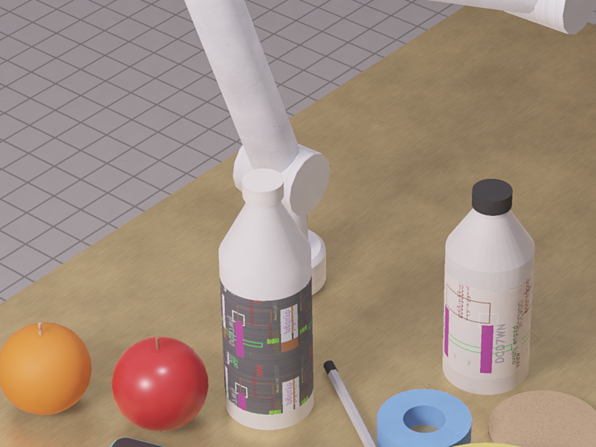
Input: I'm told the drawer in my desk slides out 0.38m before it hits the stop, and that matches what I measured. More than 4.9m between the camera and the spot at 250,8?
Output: No
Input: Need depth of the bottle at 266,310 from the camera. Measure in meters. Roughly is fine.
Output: 1.7m
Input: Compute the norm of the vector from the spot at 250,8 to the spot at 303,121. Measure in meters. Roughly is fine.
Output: 1.5m
